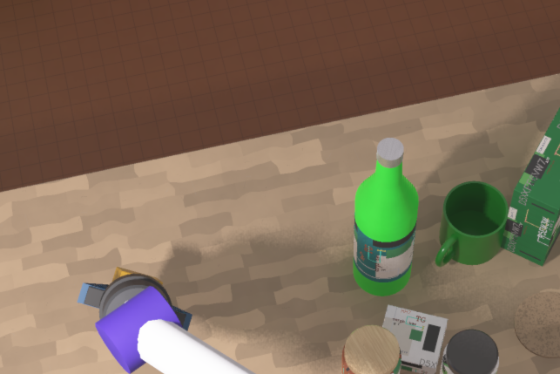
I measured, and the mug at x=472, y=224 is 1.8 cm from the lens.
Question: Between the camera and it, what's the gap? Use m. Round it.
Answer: That 1.8 cm doesn't fit this picture. I'd estimate 1.8 m.

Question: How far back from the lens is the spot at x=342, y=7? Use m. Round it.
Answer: roughly 3.1 m

